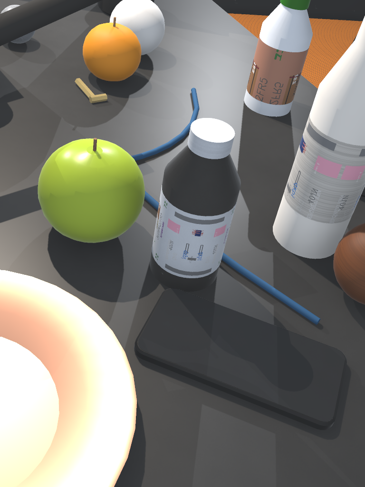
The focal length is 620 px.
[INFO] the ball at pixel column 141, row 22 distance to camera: 710 millimetres
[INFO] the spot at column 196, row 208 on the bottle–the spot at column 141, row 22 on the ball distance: 374 millimetres
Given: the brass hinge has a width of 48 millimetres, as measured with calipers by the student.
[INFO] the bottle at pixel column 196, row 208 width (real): 54 millimetres
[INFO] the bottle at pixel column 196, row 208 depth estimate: 421 millimetres
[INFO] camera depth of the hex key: 661 millimetres
